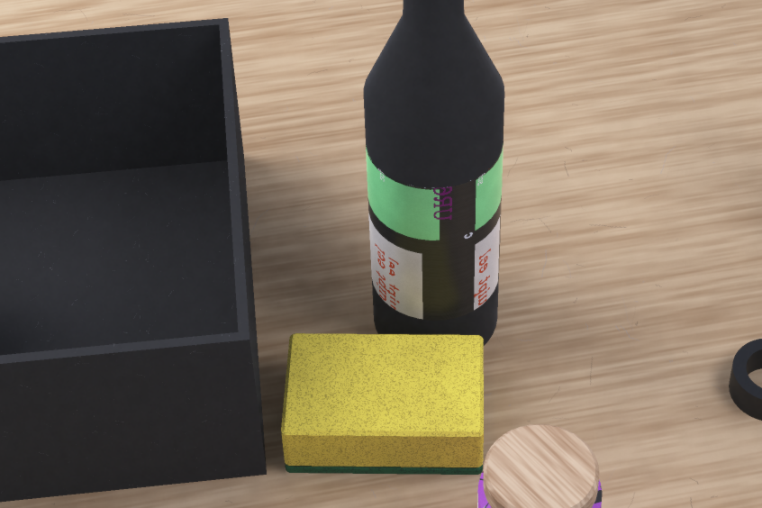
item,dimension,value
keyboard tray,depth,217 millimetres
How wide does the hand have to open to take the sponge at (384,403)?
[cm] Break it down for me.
Distance from the camera: about 99.4 cm
Opposite edges: (284, 403), (483, 404)
Span in the image = sqrt((483 - 284)^2 + (404 - 403)^2) = 199 px
Focal length: about 1780 px
Real span = distance from the camera * span in the image / focal length = 99.4 * 199 / 1780 = 11.1 cm
